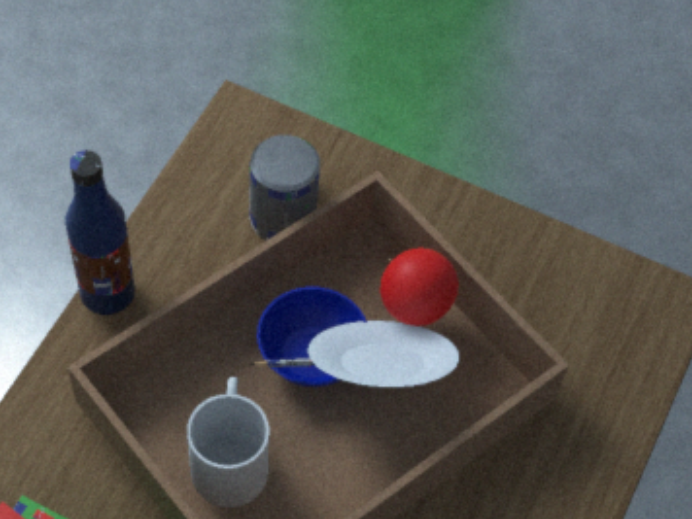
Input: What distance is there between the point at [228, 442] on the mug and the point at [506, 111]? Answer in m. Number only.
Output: 1.49
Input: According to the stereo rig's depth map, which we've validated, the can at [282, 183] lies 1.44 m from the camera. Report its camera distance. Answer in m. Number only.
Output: 1.44
